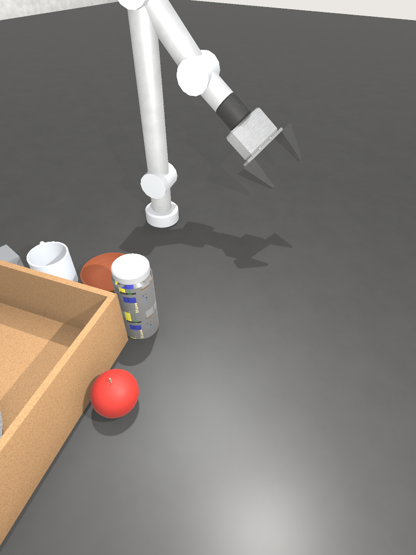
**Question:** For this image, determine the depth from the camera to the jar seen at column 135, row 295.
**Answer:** The camera is 0.514m from the jar seen at column 135, row 295.

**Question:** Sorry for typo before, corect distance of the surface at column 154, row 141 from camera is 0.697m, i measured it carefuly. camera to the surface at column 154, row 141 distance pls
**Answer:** Depth: 0.697m.

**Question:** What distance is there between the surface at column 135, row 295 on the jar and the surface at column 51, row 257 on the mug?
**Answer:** 0.279m

